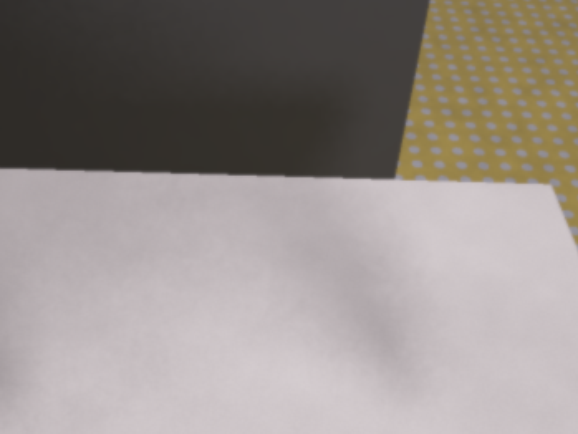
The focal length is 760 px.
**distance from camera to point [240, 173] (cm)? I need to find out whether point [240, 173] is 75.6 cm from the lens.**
Depth: 65.1 cm.

